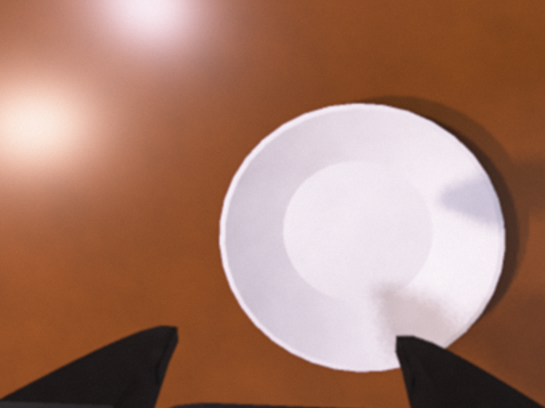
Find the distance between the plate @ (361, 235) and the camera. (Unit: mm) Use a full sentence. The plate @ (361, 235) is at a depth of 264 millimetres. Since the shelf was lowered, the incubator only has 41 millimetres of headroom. The distance between the lens and the plate @ (361, 235) is 264 millimetres.
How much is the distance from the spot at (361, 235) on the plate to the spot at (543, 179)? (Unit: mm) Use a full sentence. The Euclidean distance from the spot at (361, 235) on the plate to the spot at (543, 179) measures 101 millimetres.
